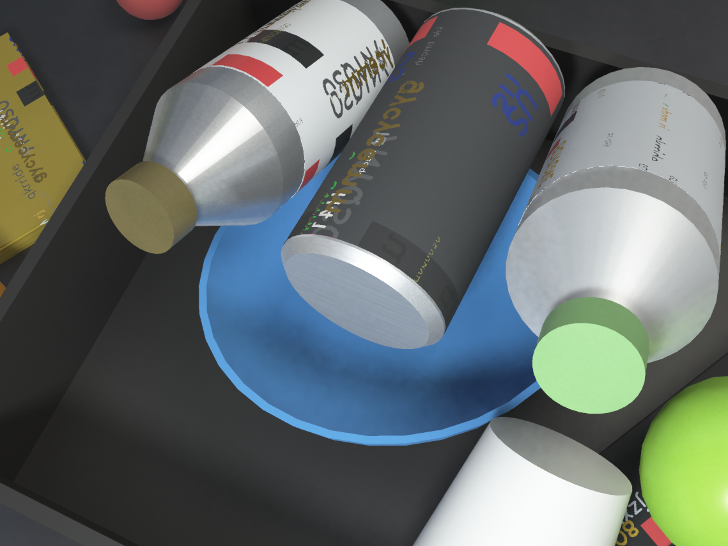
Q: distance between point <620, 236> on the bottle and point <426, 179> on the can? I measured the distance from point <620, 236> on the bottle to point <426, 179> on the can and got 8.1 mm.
It looks closer to 8.1 centimeters, so I'd double-check that 8.1 mm.
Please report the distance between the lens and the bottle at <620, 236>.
It's about 27 centimeters away.
